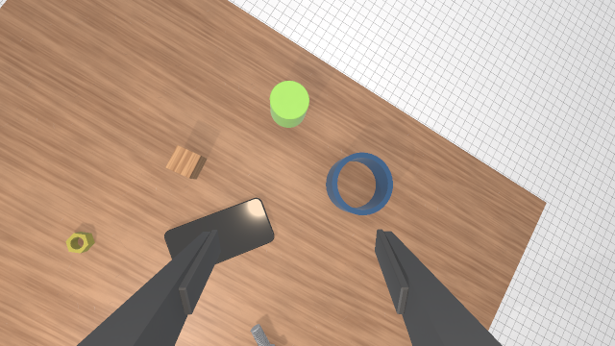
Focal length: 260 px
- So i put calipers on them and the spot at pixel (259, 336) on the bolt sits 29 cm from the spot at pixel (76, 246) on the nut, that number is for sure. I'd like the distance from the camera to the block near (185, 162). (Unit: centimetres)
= 36.8
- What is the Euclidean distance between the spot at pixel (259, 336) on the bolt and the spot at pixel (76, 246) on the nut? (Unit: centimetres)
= 29
